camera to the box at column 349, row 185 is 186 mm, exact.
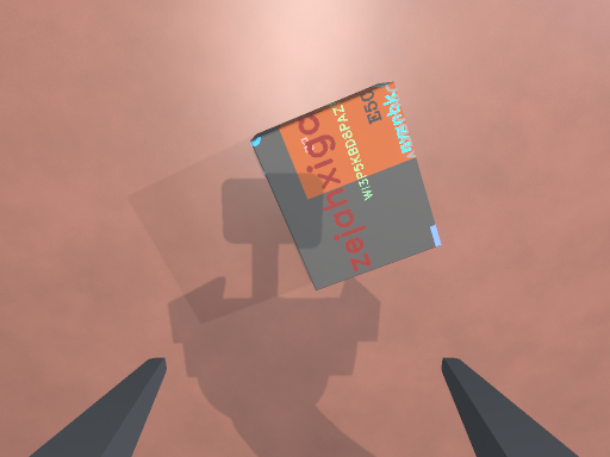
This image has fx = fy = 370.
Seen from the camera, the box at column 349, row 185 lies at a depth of 186 mm.
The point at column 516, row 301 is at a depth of 252 mm.
